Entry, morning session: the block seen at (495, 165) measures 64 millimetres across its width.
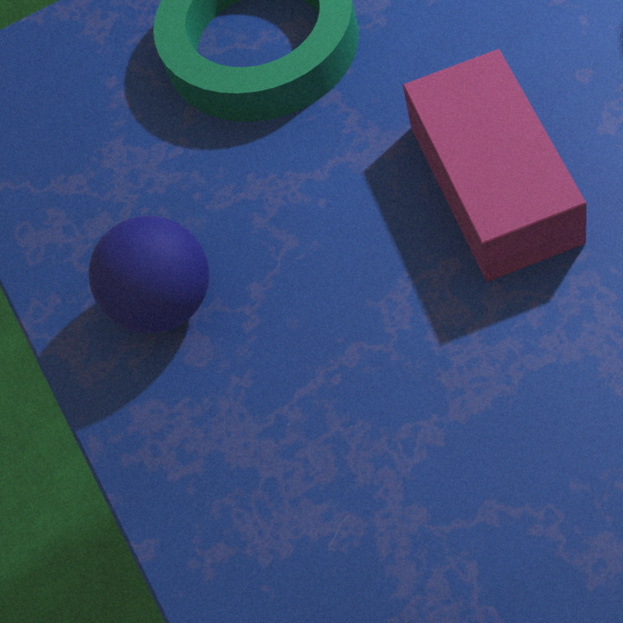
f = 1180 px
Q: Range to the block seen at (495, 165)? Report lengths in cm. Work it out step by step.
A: True size ~ 6.4 cm (as stated)
Endpoints: (442, 189), (548, 137)
Apparent size = sqrt((548 - 442)**2 + (189 - 137)**2) = 118 px
Depth = focal length * true size / apparent size = 1180 * 6.4 / 118 = 64.0 cm
